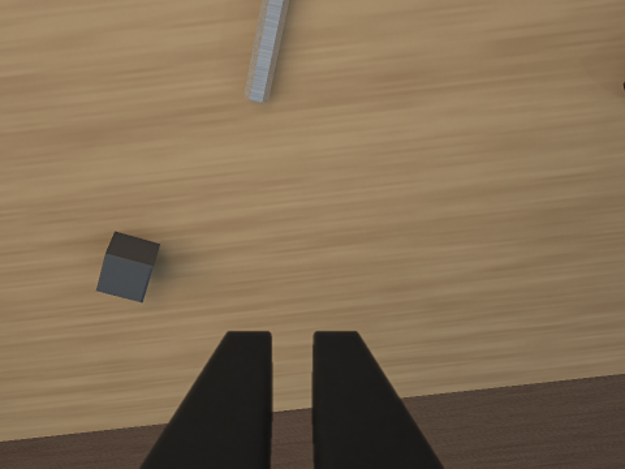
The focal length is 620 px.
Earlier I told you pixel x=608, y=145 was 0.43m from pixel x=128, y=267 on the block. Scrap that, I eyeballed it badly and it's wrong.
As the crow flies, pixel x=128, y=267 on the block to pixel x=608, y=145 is 0.21m.
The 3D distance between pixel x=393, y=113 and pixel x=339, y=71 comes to 0.029m.
